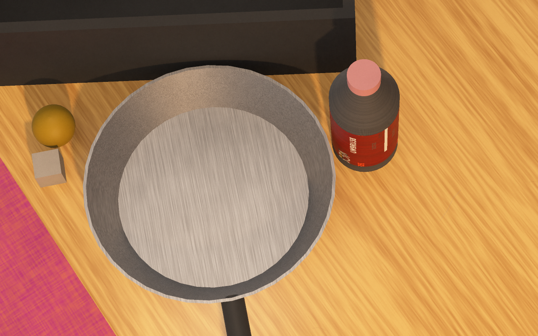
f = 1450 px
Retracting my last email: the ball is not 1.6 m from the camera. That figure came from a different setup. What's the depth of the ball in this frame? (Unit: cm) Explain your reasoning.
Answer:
True size ≈ 4.2 cm
Edge pixels: (38, 110), (68, 141)
Size in pixels = √((68 - 38)² + (141 - 110)²) = 43 px
Depth = focal length · true size / size in pixels = 1450 · 4.2 / 43 = 141.6 cm
